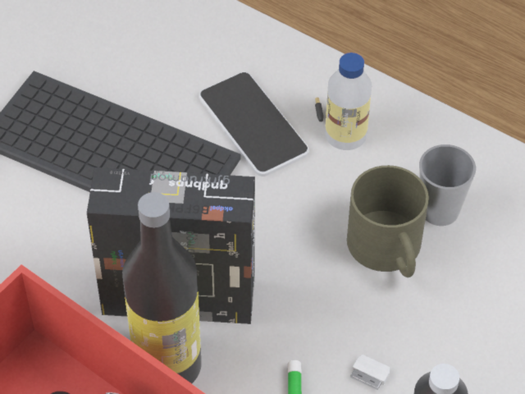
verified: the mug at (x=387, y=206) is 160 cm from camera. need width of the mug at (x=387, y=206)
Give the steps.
Depth ~ 160.0 cm (from the question)
Edges: (349, 213), (424, 225)
Apparent size = sqrt((424 - 349)**2 + (225 - 213)**2) = 76 px
Focal length ~ 1480 px
Real size = depth * apparent size / focal length = 160.0 * 76 / 1480 = 8.2 cm
